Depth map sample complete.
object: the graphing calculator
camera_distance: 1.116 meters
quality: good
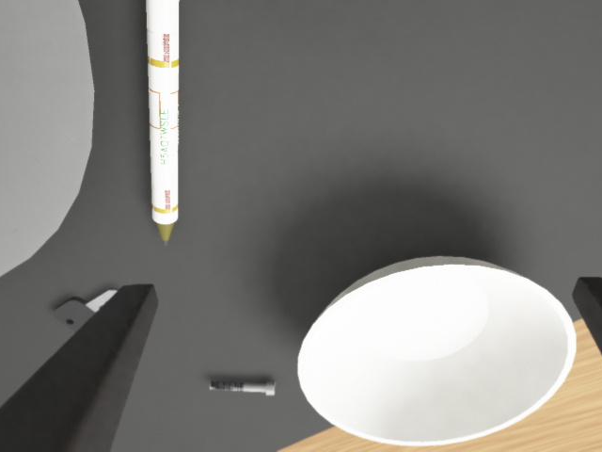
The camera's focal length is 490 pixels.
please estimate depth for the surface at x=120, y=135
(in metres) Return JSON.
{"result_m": 0.195}
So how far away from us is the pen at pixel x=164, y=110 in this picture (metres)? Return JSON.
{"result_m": 0.178}
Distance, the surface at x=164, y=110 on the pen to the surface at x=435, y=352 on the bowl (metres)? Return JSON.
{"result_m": 0.181}
